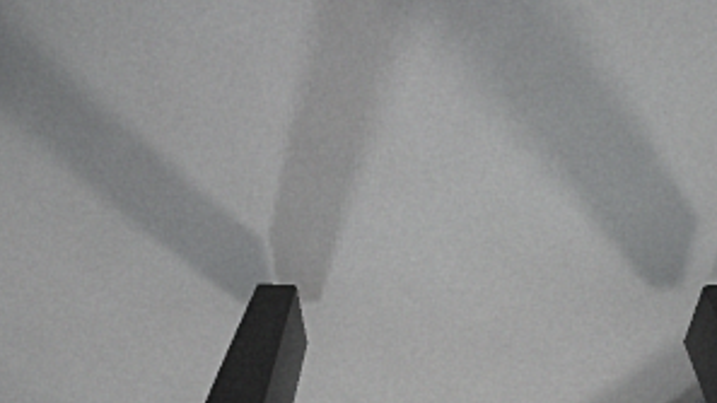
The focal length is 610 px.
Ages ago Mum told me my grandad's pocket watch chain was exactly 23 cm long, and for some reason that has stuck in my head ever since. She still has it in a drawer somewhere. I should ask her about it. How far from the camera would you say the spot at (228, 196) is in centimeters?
9.5 cm
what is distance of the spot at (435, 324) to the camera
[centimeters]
10.5 cm
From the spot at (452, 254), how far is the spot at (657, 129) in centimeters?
3.8 cm
